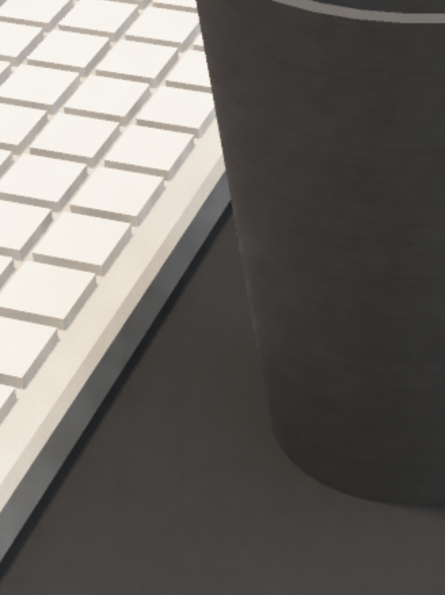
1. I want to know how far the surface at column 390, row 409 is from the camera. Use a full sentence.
The camera depth at the surface at column 390, row 409 is 30.3 cm.
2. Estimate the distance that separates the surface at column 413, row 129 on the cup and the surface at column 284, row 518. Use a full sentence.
The vector from the surface at column 413, row 129 on the cup to the surface at column 284, row 518 has a length of 9.2 cm.
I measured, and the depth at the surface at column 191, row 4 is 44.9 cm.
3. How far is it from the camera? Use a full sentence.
In camera coordinates, the surface at column 191, row 4 has a depth of 44.9 cm.
